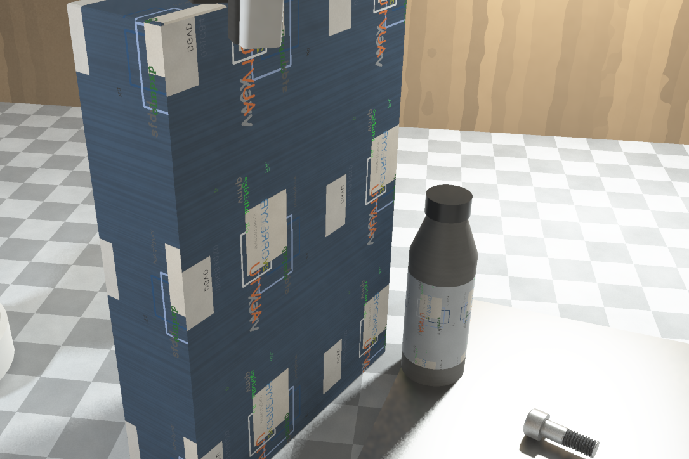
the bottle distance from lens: 21.3 in
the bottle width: 1.8 in
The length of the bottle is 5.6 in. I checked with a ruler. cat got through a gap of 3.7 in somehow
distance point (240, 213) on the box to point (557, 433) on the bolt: 10 in
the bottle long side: 5.6 in
